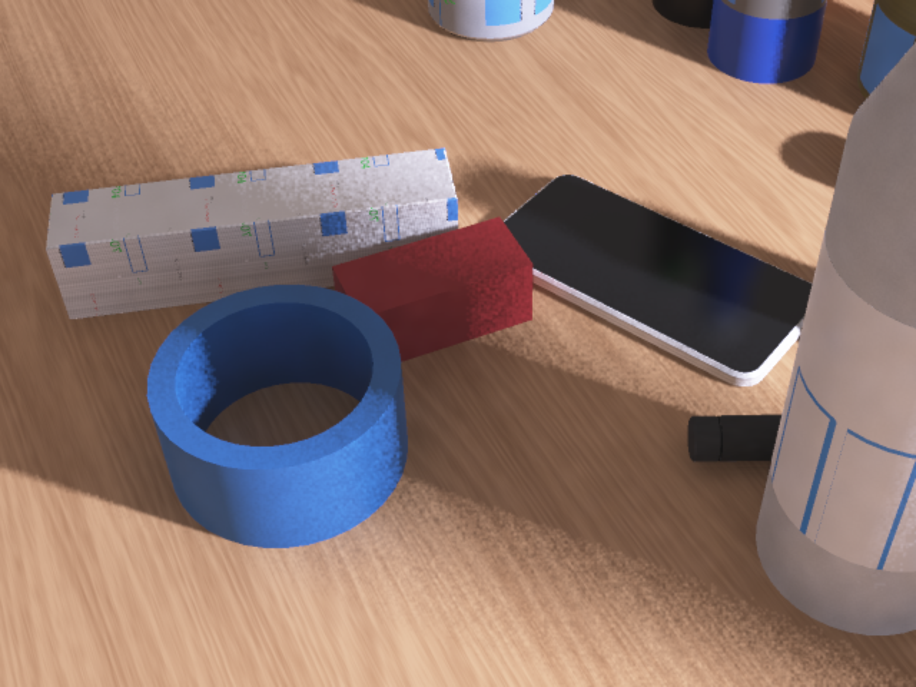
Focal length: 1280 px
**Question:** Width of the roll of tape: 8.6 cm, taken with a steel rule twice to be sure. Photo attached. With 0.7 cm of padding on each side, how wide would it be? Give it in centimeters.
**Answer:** 10 cm

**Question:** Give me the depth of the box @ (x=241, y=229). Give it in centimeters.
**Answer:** 52.4 cm

